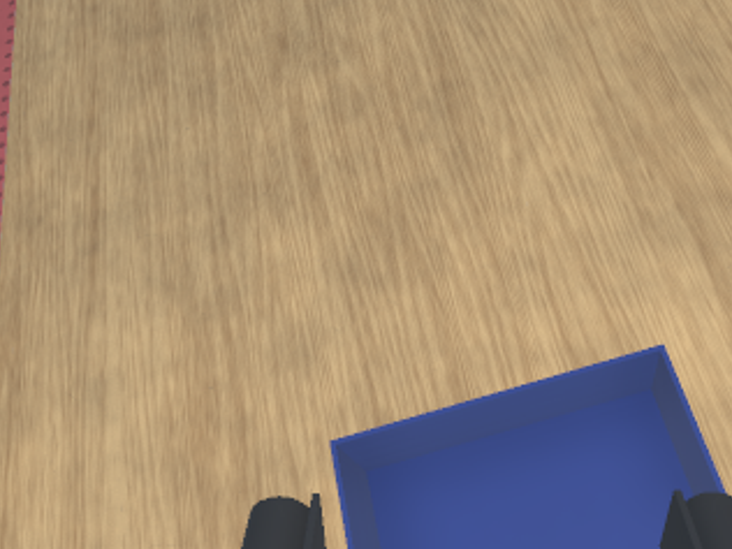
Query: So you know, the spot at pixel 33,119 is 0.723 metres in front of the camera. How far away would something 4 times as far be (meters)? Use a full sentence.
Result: Going by the figure you gave, it's 2.892 metres.
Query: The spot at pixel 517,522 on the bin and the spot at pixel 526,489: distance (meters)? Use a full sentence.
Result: The vector from the spot at pixel 517,522 on the bin to the spot at pixel 526,489 has a length of 0.02 metres.
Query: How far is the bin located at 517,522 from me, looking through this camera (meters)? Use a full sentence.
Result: The camera sees the bin located at 517,522 at a depth of 0.443 metres.
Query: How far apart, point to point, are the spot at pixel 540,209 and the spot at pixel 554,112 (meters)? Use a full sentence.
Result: As the crow flies, the spot at pixel 540,209 to the spot at pixel 554,112 is 0.091 metres.
